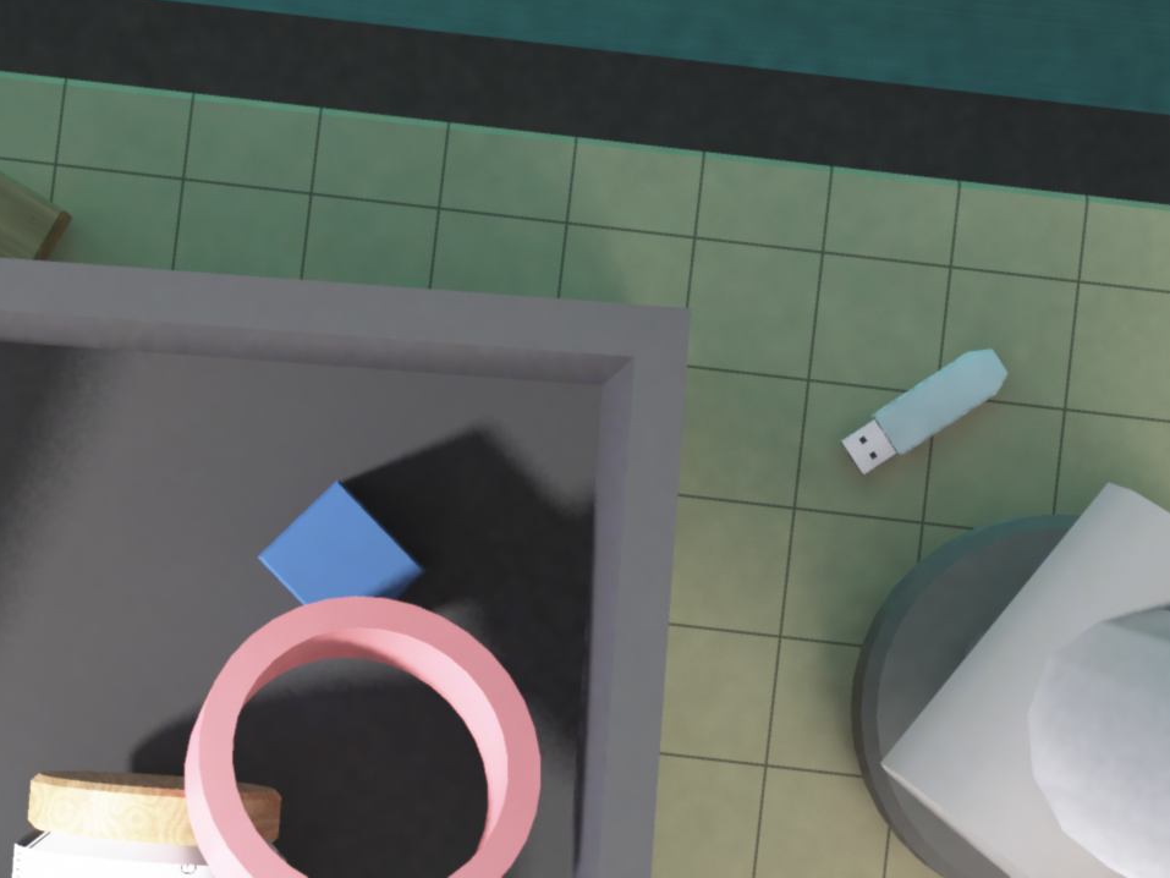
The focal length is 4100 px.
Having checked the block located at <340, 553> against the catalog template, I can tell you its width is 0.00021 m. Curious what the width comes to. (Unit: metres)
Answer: Roughly 0.031 m. The 0.00021 m figure must have the wrong number or unit.
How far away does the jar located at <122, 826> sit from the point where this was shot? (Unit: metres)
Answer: 1.116 m
